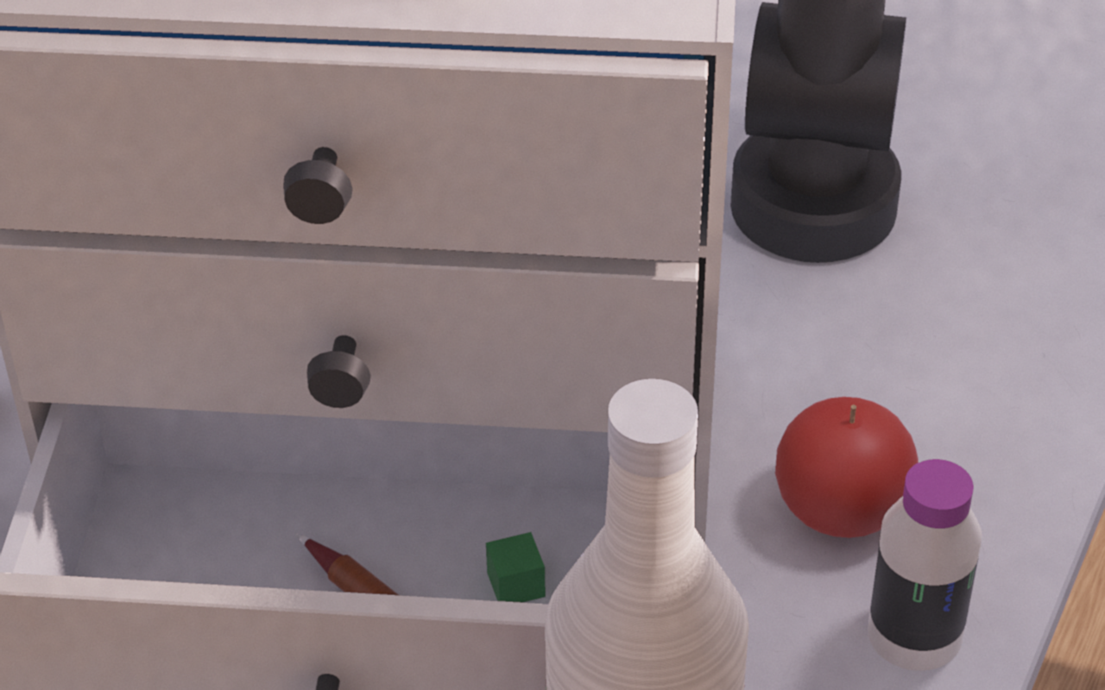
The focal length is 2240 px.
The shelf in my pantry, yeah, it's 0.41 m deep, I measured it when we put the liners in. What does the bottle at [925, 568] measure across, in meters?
0.044
